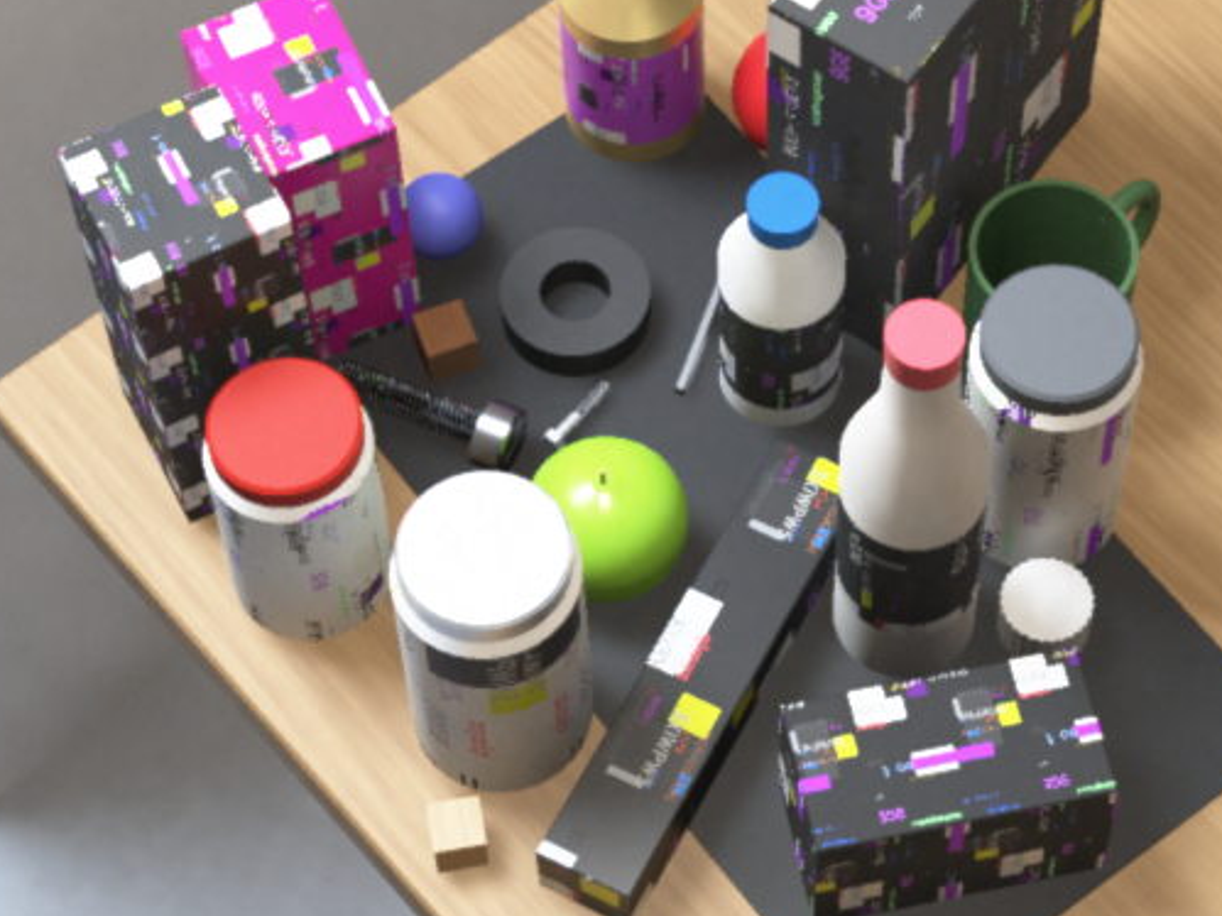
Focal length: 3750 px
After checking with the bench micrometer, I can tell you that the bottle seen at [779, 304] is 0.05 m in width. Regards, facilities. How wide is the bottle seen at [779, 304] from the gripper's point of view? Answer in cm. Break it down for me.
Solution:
Physical size = 5.0 cm, as given
So the width is 5.0 cm.
